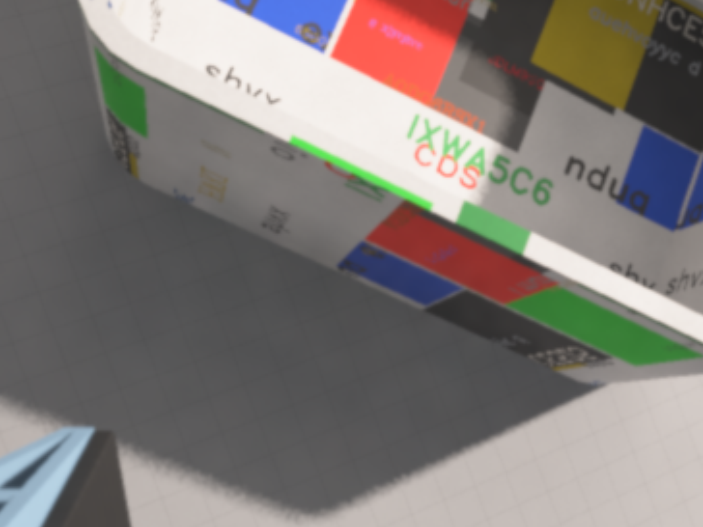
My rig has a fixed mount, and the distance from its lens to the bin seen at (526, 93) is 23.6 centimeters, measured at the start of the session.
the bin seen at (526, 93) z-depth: 23.6 centimeters.
